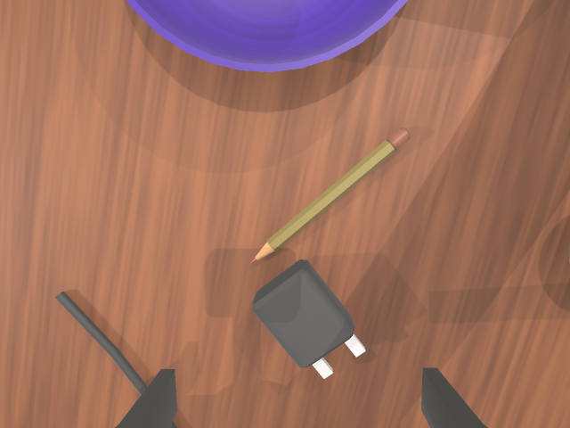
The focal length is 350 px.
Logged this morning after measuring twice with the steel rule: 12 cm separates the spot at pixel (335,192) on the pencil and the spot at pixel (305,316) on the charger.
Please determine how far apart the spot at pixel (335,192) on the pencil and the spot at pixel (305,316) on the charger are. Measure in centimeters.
12 cm
